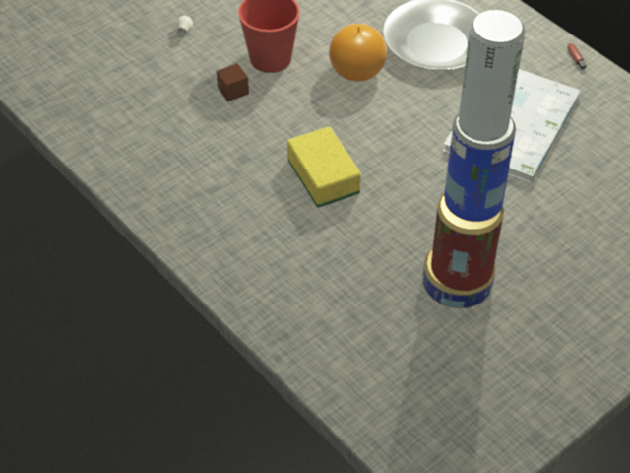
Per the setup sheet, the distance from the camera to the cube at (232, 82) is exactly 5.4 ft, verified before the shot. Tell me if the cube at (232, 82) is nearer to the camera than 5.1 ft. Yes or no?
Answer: No.
